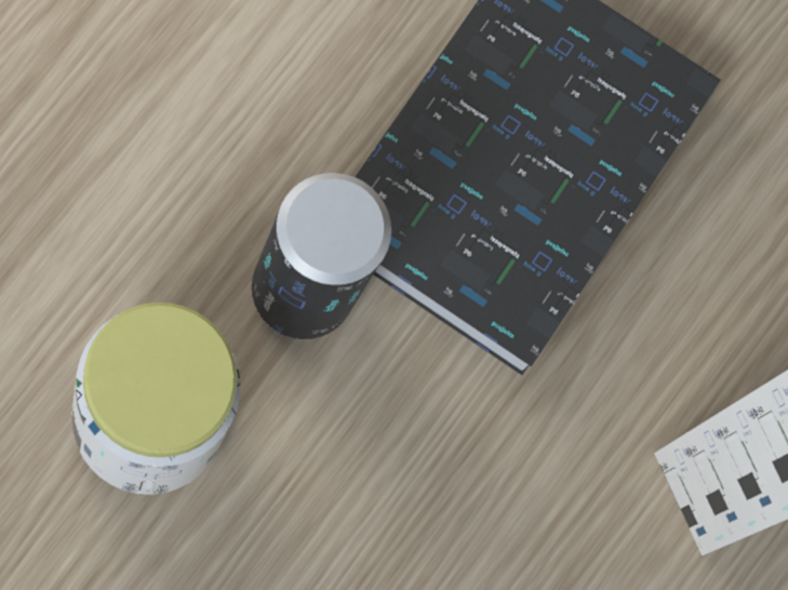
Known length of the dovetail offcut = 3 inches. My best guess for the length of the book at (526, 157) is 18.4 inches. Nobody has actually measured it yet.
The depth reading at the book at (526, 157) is 49.3 inches.
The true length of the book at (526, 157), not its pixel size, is 7.4 inches.
